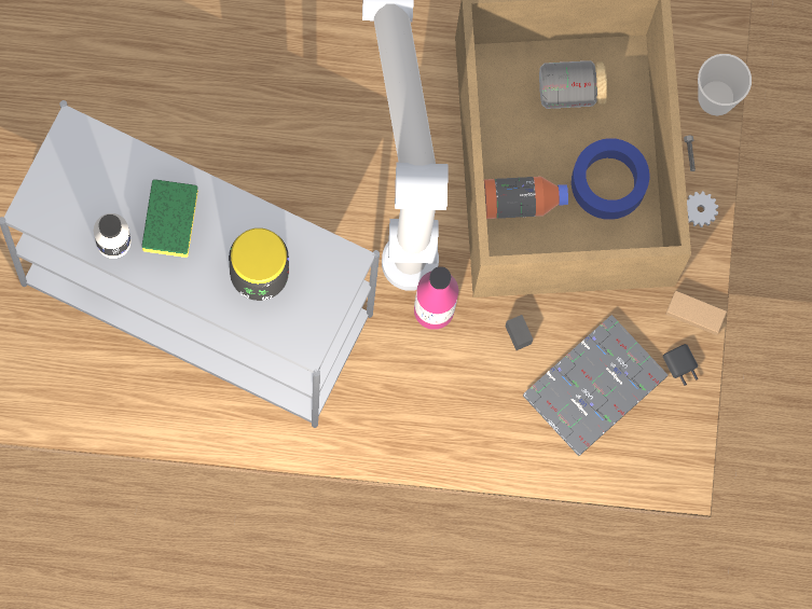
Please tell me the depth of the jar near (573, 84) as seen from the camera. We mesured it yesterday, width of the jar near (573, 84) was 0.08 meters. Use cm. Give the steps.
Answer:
Actual size = 8.0 cm (as stated)
Edges: (572, 61), (574, 106)
Size in the image = sqrt((574 - 572)^2 + (106 - 61)^2) = 45 px
Focal length ≈ 3570 px
Distance = focal length * actual size / size in the image = 3570 * 8.0 / 45 = 634.7 cm
